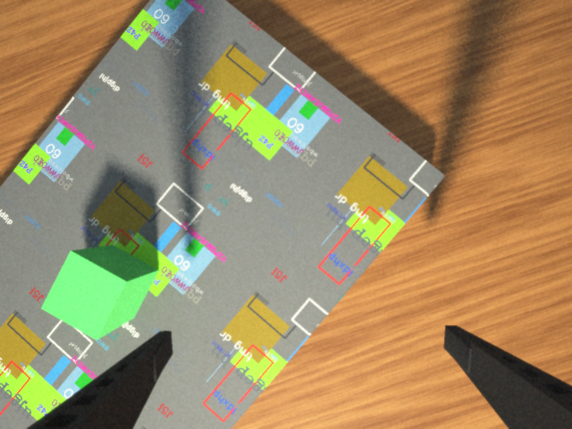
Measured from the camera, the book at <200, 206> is 14.1 cm away.
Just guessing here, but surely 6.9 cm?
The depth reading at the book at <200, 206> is 14.1 cm.
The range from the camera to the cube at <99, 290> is 11.6 cm.
